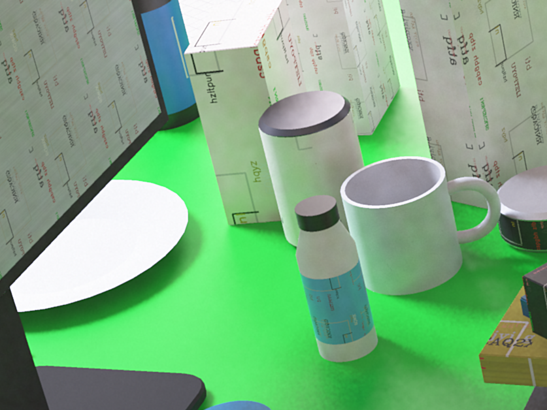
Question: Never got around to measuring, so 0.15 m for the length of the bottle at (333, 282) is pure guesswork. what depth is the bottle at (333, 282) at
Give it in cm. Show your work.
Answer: Physical size: about 12.4 cm
Endpoints: (313, 196), (352, 360)
Size in pixels = sqrt((352 - 313)^2 + (360 - 196)^2) = 169 px
Focal length: about 2160 px
Distance = focal length * physical size / size in pixels = 2160 * 12.4 / 169 = 158.5 cm
